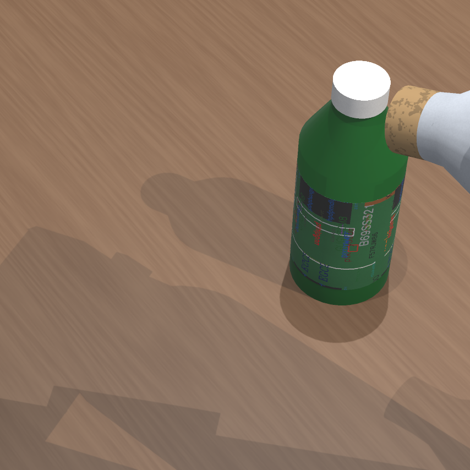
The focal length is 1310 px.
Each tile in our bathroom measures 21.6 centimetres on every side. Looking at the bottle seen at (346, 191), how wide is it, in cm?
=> 5.9 cm
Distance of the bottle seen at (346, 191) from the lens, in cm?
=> 70.4 cm
